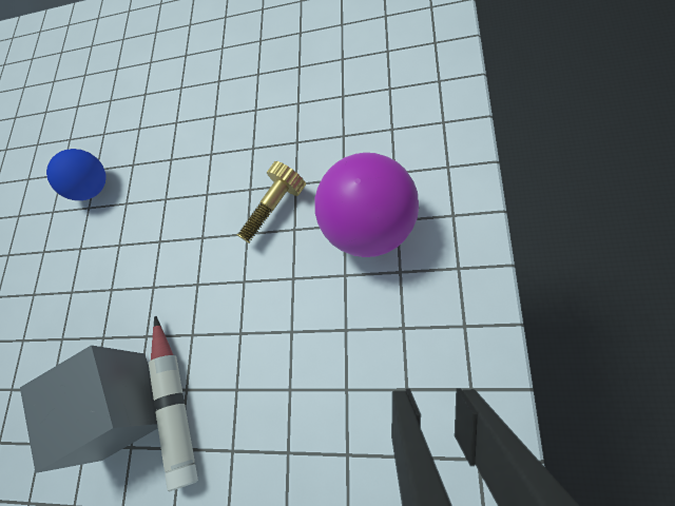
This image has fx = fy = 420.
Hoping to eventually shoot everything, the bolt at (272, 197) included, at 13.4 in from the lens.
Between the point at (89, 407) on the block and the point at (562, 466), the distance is 41.7 in.
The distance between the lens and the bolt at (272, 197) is 11.9 in.
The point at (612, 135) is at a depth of 47.2 in.
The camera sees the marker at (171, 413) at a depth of 10.6 in.
